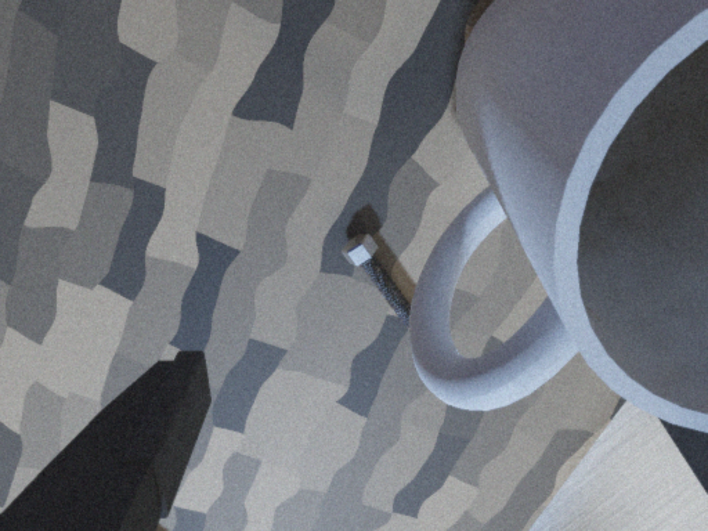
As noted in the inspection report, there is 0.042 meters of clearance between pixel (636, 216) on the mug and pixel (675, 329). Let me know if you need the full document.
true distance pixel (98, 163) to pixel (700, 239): 0.131 meters
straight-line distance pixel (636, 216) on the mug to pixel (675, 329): 0.042 meters
